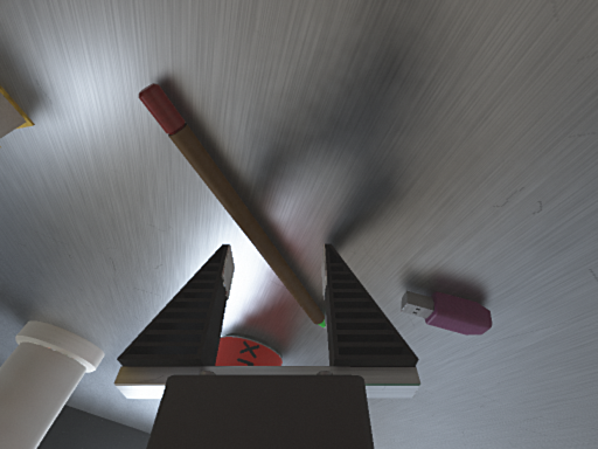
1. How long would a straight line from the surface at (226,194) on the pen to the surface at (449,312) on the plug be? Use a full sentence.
Measured point to point, the surface at (226,194) on the pen and the surface at (449,312) on the plug are 104 millimetres apart.
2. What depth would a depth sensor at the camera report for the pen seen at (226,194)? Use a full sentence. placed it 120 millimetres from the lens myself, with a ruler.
The camera depth at the pen seen at (226,194) is 120 millimetres.
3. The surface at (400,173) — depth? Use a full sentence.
Measured from the camera, the surface at (400,173) is 103 millimetres away.
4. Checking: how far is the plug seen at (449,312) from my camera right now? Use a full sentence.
The camera depth at the plug seen at (449,312) is 134 millimetres.
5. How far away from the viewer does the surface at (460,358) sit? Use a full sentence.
The surface at (460,358) sits 181 millimetres from the camera.
